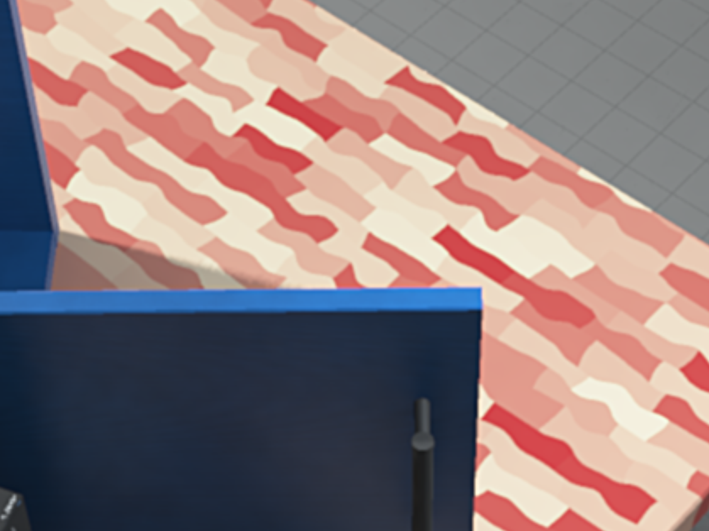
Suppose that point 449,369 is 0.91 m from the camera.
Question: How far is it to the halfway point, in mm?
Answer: 455 millimetres

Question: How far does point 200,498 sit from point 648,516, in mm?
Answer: approximately 235 millimetres

